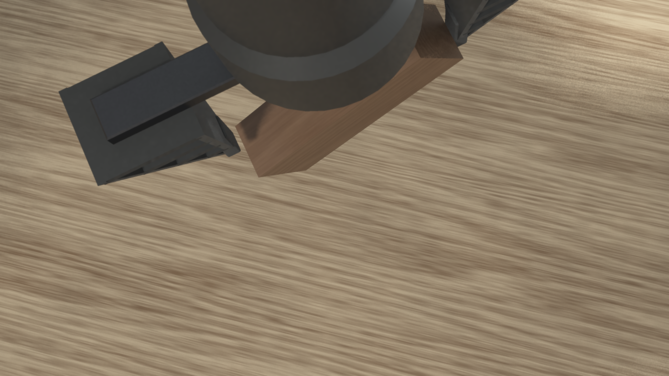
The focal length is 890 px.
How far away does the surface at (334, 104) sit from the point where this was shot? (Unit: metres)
Roughly 0.226 meters from the viewpoint.
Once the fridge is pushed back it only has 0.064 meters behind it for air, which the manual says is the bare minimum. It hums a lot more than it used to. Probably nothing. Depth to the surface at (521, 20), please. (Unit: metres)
About 0.682 meters.
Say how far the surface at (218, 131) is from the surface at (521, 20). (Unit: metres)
Straight line: 0.454 meters.
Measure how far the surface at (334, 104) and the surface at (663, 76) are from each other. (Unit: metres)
approx 0.491 meters
